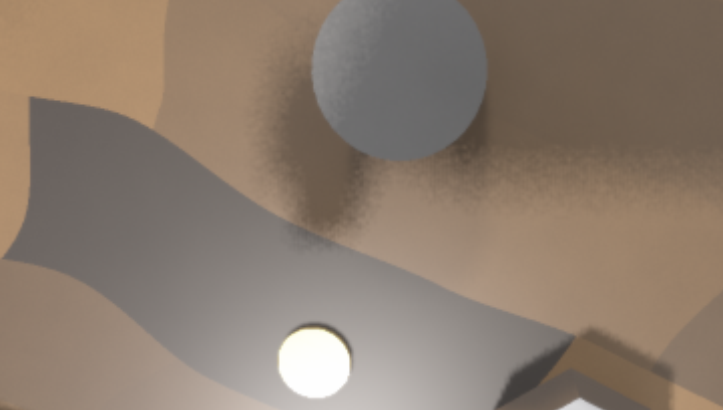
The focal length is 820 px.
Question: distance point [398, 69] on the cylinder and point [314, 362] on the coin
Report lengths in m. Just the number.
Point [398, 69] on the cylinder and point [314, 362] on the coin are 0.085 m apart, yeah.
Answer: 0.085

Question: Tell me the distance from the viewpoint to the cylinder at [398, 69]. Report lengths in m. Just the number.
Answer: 0.148

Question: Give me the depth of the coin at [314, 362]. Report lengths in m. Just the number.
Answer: 0.202

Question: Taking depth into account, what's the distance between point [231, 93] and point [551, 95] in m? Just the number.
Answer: 0.073

